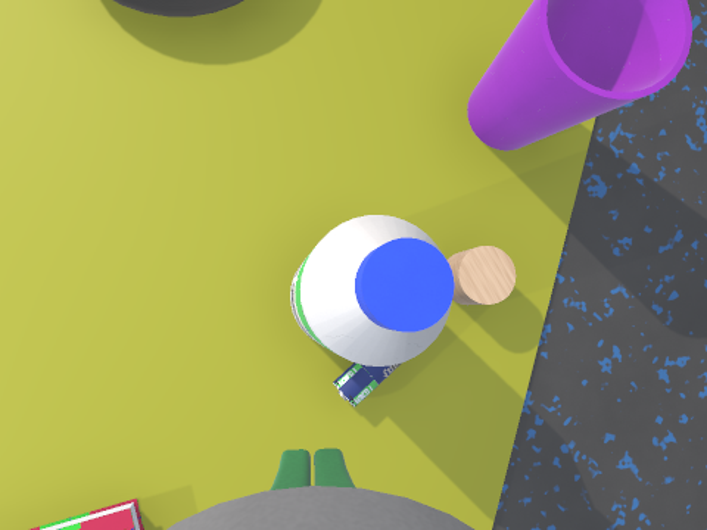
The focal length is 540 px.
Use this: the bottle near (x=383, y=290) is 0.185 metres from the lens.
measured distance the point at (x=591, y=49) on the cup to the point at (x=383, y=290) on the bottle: 0.222 metres
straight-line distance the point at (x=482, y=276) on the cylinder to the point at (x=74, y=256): 0.244 metres
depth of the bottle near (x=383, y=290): 0.185 metres
